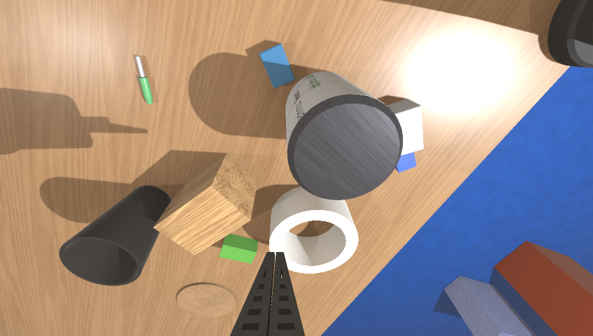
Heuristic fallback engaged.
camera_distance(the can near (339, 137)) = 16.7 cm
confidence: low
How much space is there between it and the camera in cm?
13.6 cm, roughly.
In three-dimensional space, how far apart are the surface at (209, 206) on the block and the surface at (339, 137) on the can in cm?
About 14.1 cm apart.
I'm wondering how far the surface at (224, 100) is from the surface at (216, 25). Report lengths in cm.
It comes to 6.4 cm.
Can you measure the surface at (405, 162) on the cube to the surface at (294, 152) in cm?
About 16.6 cm, straight-line.
